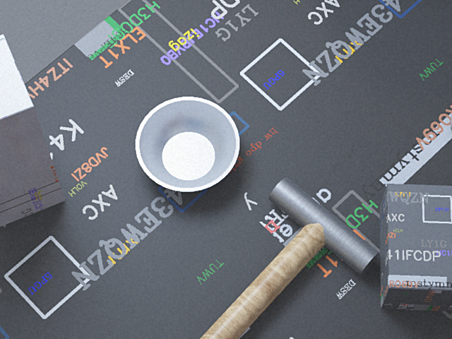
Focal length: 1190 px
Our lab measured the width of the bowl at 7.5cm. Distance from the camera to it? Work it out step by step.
Actual size = 7.5 cm (your figure)
Edges: (152, 179), (222, 109)
Size in the image = √((222 − 152)² + (179 − 109)²) = 99 px
Depth = focal length × actual size ÷ size in the image = 1190 × 7.5 ÷ 99 = 90.2 cm
